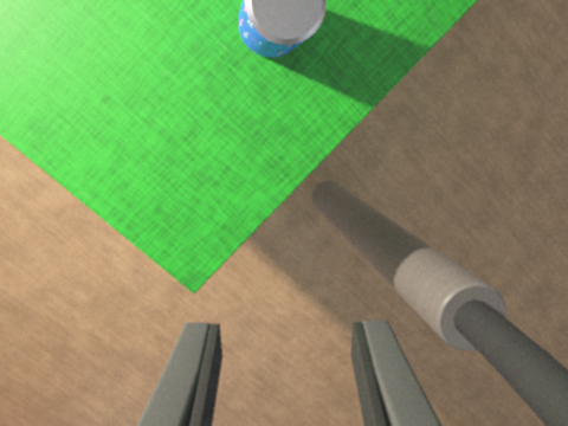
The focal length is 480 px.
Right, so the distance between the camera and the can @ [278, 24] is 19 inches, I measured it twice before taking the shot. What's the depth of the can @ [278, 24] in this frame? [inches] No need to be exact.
19
